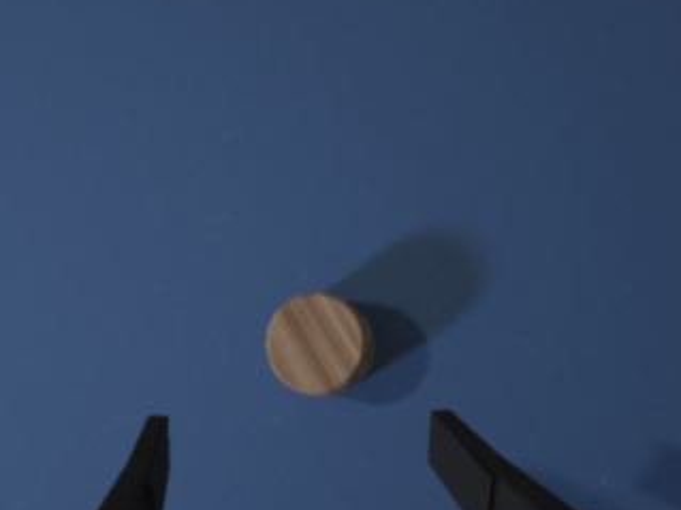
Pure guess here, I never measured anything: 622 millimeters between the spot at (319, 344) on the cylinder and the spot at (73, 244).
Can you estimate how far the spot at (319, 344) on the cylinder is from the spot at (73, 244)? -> 152 millimeters
